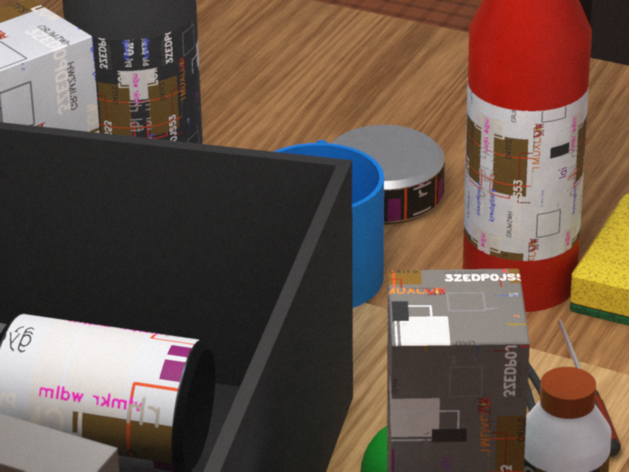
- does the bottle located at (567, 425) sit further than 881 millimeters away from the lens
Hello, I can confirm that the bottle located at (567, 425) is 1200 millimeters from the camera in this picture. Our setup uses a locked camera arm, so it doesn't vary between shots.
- yes
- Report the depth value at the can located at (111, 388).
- 1172 millimeters
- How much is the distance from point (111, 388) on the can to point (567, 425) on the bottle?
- 240 millimeters
